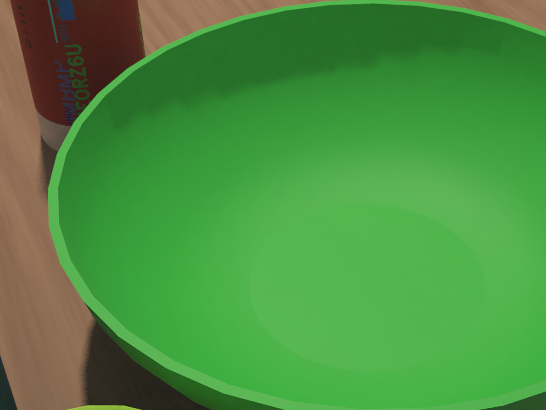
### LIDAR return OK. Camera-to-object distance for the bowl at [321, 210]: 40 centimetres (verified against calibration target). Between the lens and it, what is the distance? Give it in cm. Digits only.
40

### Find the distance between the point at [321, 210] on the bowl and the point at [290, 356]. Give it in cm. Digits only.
7.4

